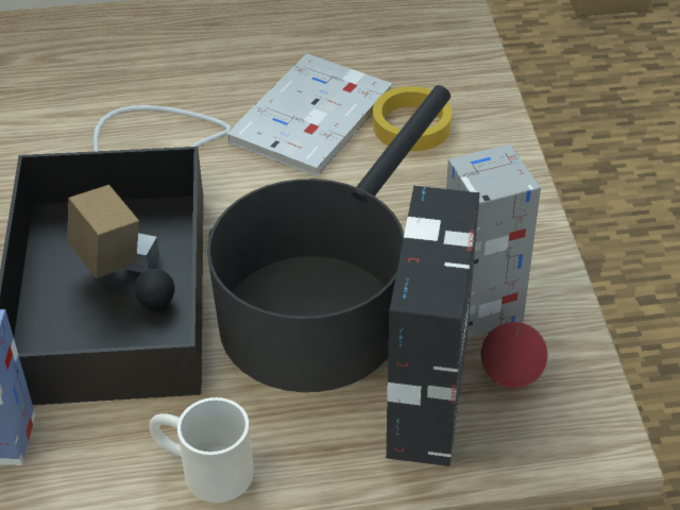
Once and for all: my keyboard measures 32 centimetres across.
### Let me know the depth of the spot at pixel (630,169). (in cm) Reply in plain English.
Measured from the camera, the spot at pixel (630,169) is 270.6 centimetres away.

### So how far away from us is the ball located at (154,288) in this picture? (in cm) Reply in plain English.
The camera is separated from the ball located at (154,288) by 138.6 centimetres.

